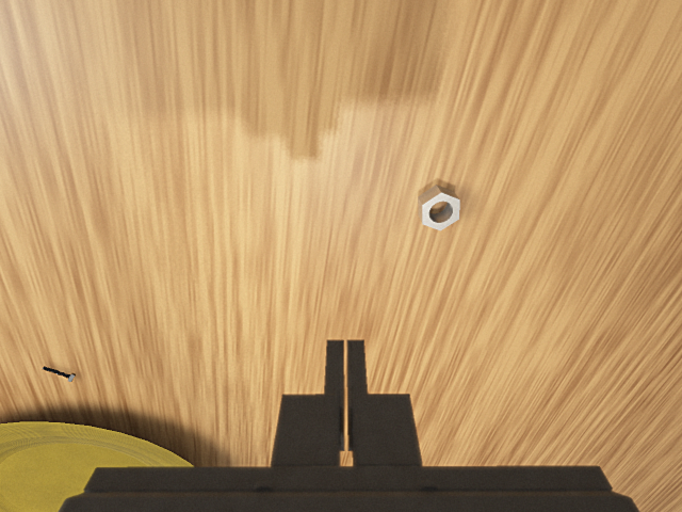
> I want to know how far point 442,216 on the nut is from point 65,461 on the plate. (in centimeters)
About 33 centimeters
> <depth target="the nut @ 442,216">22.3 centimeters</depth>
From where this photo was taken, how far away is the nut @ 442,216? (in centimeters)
22.3 centimeters
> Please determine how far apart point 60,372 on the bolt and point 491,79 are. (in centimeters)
About 30.2 centimeters
